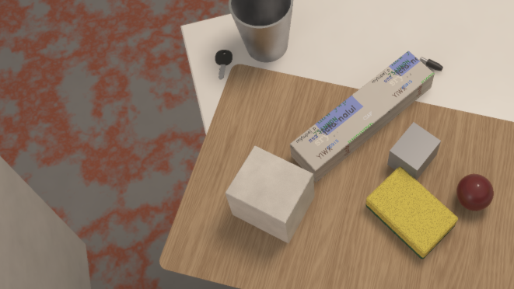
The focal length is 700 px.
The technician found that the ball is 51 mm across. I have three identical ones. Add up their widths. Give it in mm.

153

